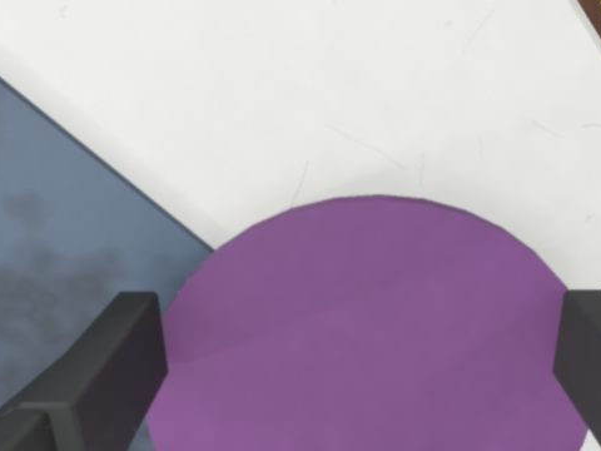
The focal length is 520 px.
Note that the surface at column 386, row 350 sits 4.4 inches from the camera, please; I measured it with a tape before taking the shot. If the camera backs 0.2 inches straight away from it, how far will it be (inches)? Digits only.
4.6
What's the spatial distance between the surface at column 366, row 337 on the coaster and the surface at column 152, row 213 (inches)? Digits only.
2
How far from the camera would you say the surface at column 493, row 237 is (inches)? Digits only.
4
